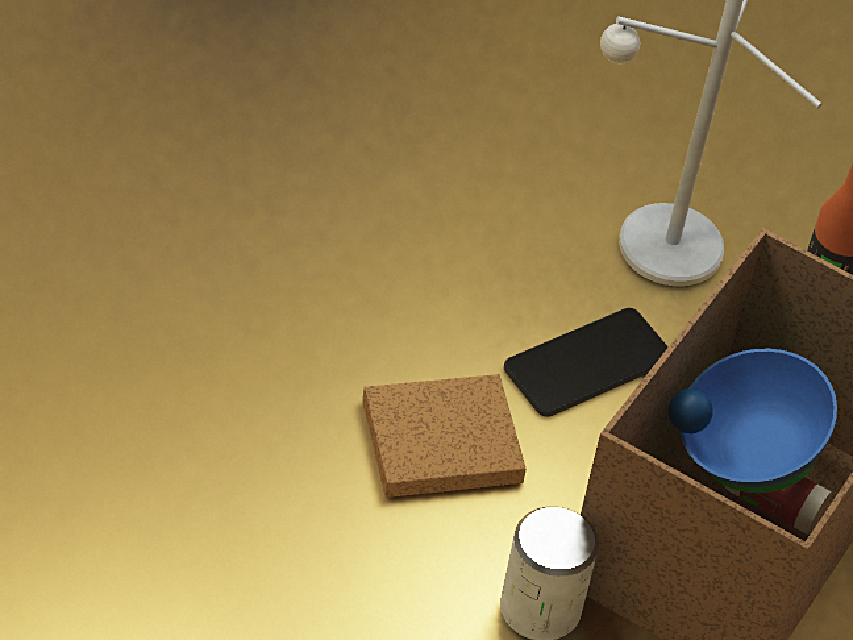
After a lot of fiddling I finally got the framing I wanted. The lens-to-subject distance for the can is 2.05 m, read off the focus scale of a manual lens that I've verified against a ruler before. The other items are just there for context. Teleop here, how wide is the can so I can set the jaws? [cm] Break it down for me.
Depth = 205.0 cm (as stated)
Edges: (508, 563), (588, 583)
Size in pixels = sqrt((588 - 508)**2 + (583 - 563)**2) = 82 px
Focal length ~ 2360 px
Actual size = depth * size in pixels / focal length = 205.0 * 82 / 2360 = 7.1 cm
